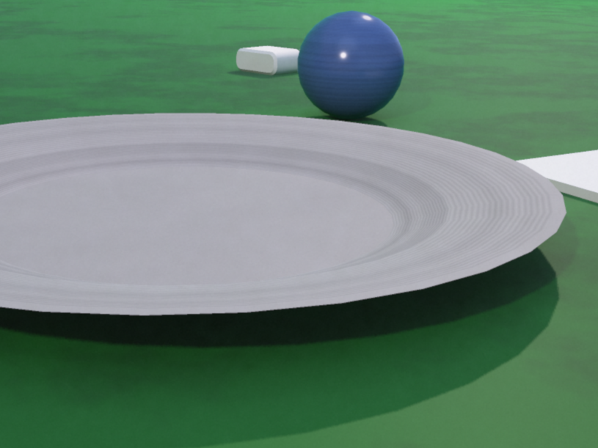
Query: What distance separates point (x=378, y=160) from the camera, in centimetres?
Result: That's 31.7 cm.
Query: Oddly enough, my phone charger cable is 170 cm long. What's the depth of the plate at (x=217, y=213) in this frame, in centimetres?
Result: The depth is 27.3 cm.
